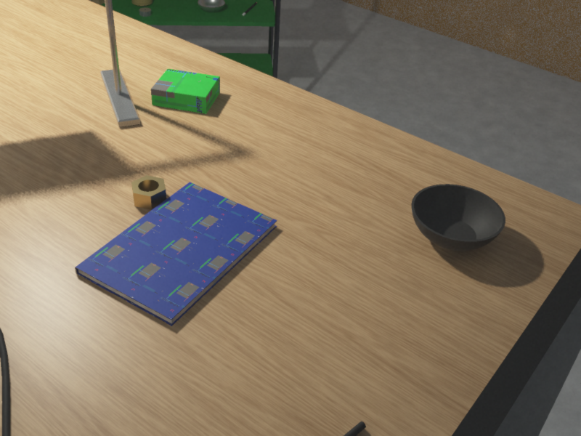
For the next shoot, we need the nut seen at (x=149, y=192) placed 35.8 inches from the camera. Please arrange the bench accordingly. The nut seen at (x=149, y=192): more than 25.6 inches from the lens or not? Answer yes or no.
Yes

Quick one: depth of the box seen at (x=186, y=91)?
38.7 inches

